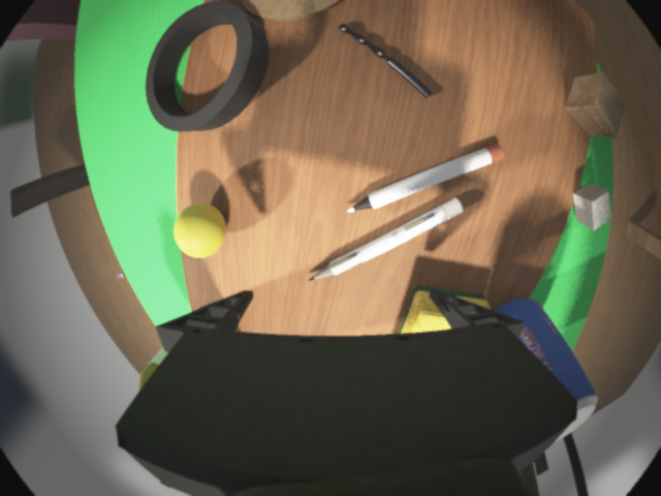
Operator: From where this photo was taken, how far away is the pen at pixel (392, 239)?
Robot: 6 in
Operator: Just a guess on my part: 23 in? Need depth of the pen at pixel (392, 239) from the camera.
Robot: 6 in
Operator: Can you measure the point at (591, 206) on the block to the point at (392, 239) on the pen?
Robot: 6 in
